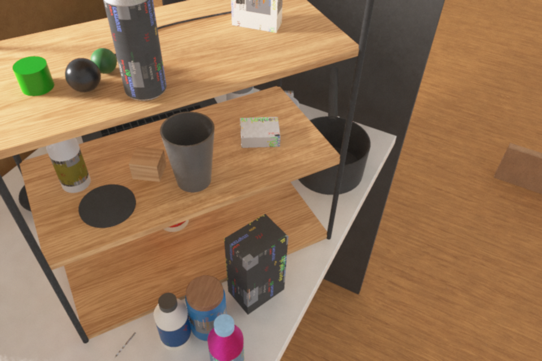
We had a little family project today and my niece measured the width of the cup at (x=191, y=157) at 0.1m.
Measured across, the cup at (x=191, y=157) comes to 0.1m.
